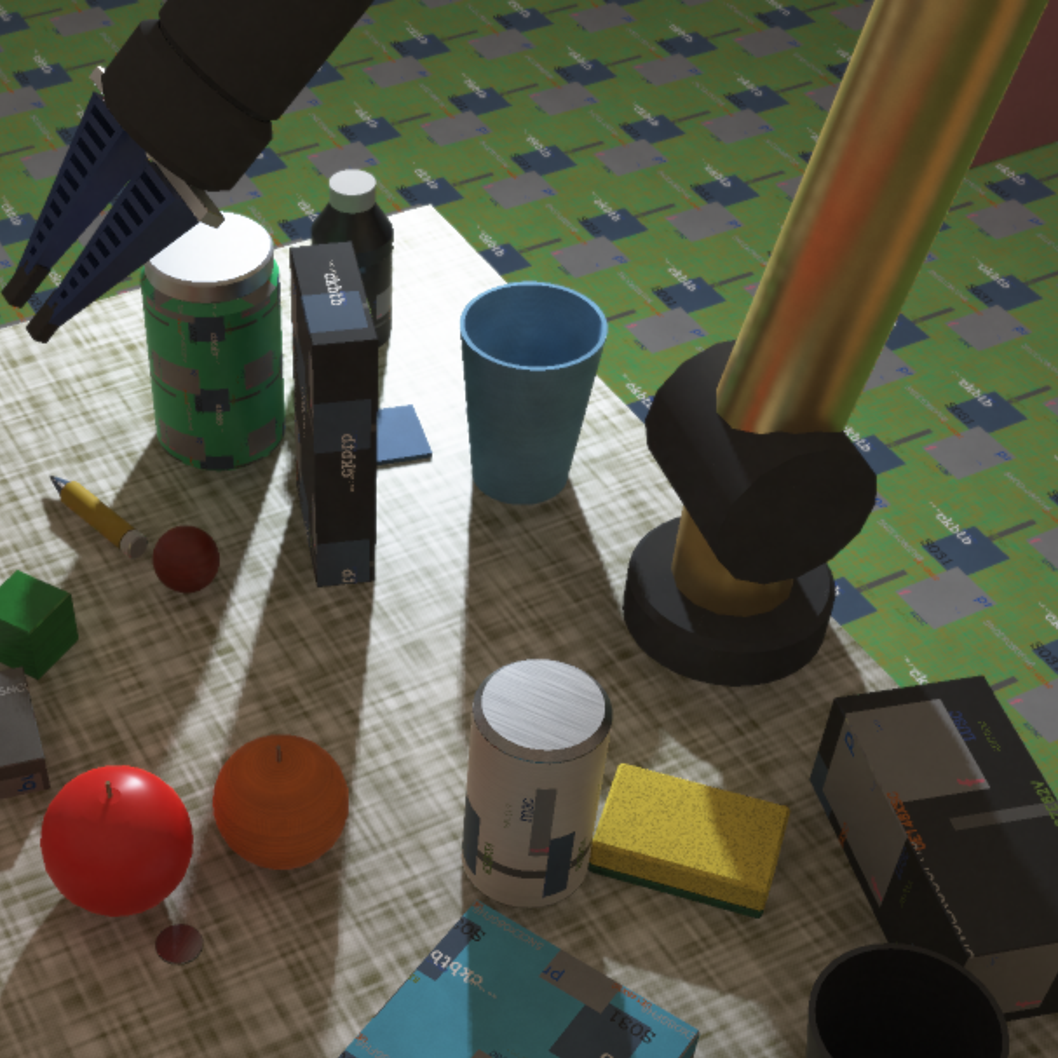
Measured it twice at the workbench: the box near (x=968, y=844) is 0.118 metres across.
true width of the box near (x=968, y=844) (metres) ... 0.118
